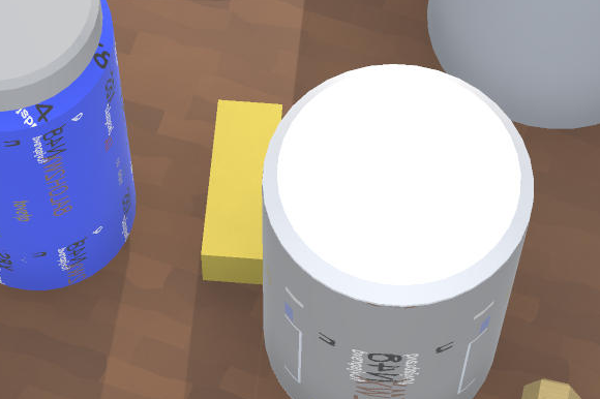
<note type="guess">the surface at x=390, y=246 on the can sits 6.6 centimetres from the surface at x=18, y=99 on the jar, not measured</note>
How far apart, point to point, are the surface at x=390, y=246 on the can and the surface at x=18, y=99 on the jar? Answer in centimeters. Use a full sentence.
A string stretched from the surface at x=390, y=246 on the can to the surface at x=18, y=99 on the jar would measure 10.7 centimetres.

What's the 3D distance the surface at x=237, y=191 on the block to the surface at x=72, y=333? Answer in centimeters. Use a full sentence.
The distance from the surface at x=237, y=191 on the block to the surface at x=72, y=333 is 6.9 centimetres.

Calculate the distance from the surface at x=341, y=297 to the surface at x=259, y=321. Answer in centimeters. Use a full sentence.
Measured point to point, the surface at x=341, y=297 and the surface at x=259, y=321 are 11.2 centimetres apart.

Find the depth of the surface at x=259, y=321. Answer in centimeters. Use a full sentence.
Seen from the camera, the surface at x=259, y=321 lies at a depth of 63.3 centimetres.

